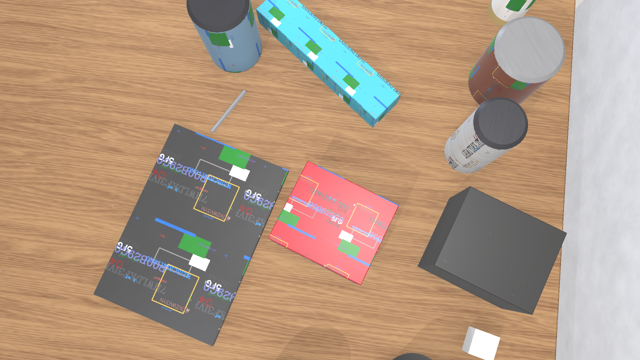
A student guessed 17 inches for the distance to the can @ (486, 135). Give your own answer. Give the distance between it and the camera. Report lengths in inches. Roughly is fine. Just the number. 20
